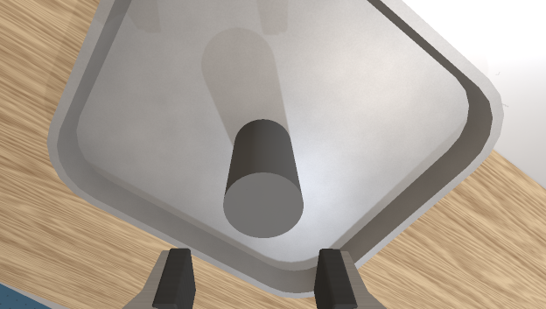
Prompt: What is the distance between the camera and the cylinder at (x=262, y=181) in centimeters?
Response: About 13.8 centimeters.

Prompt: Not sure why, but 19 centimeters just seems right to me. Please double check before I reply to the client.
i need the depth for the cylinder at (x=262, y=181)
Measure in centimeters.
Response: About 13.8 centimeters.

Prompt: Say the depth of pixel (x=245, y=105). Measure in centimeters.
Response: About 19 centimeters.

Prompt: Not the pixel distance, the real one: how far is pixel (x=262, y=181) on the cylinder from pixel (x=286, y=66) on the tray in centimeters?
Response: About 7.7 centimeters.

